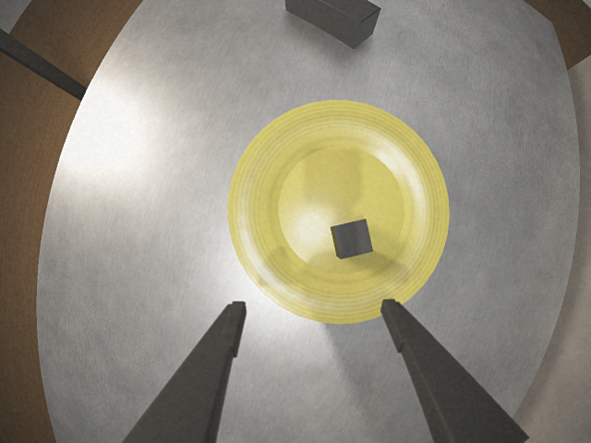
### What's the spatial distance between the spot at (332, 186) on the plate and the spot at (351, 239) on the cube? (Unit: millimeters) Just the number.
55

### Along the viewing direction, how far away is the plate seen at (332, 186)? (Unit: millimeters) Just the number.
234

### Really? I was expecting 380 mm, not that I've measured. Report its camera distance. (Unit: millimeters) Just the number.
234

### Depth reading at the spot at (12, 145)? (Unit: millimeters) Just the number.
1112

